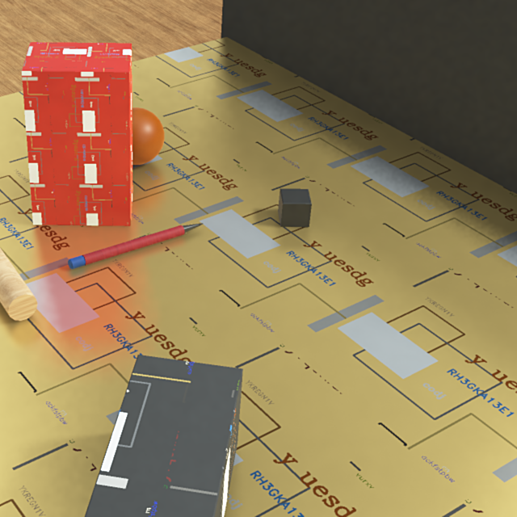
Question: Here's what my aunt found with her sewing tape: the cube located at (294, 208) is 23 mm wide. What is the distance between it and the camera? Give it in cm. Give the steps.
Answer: True size ~ 2.3 cm (from the question)
Edge pixels: (278, 208), (310, 208)
Size in the image = 310 - 278 = 32 px
Focal length ~ 1000 px
Depth = focal length * true size / size in the image = 1000 * 2.3 / 32 = 71.9 cm
